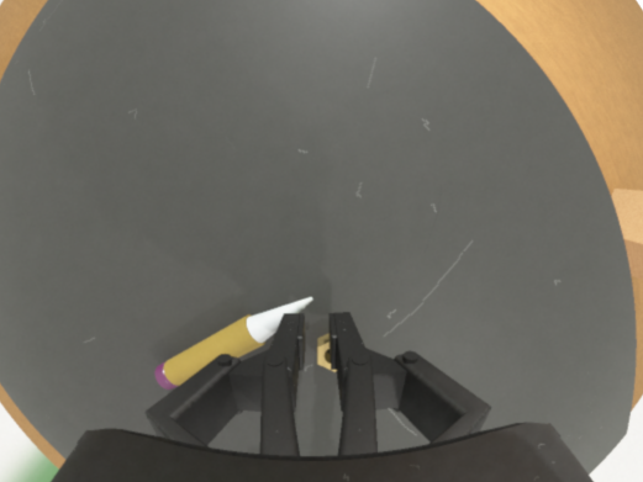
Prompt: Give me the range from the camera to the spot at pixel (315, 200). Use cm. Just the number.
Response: 10.9

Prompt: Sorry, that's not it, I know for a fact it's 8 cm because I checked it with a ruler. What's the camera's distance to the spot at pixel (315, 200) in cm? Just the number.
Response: 8

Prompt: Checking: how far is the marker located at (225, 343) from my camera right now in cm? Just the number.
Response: 7.6

